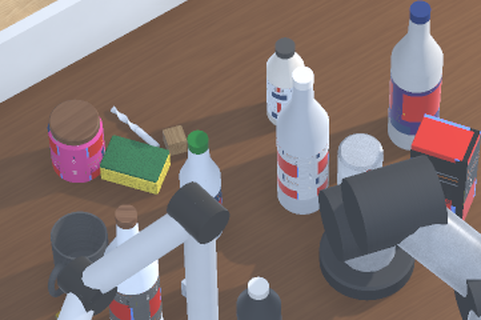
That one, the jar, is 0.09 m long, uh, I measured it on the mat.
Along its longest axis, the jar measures 0.09 m.
